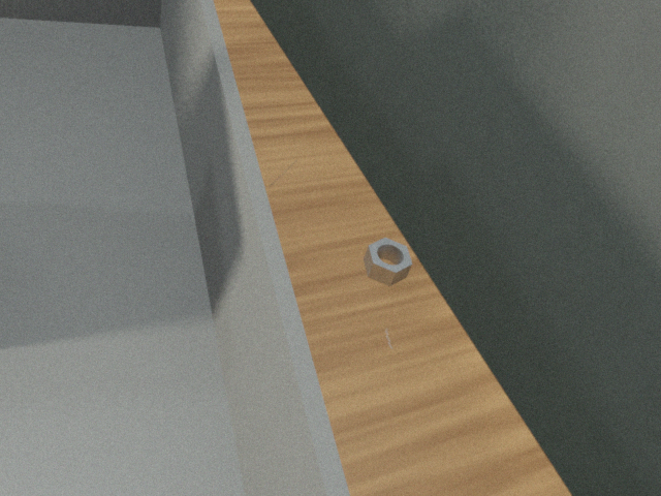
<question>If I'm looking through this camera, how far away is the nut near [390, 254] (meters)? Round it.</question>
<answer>0.29m</answer>
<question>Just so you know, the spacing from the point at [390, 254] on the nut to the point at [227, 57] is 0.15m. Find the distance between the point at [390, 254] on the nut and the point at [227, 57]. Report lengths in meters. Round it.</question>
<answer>0.15m</answer>
